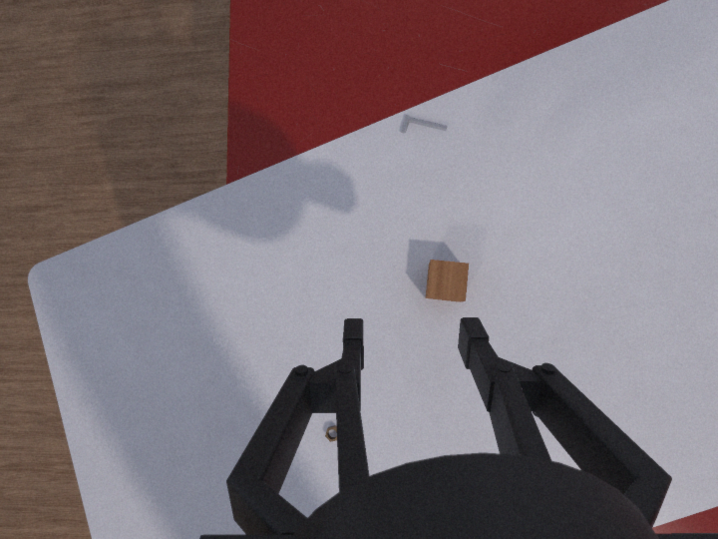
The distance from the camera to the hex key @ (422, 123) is 12.5in.
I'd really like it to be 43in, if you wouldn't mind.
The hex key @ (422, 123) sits 12.5in from the camera.
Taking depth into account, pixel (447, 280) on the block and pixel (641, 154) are 6.9in apart.
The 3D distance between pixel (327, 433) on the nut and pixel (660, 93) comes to 14in.
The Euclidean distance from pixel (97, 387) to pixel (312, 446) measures 7.2in.
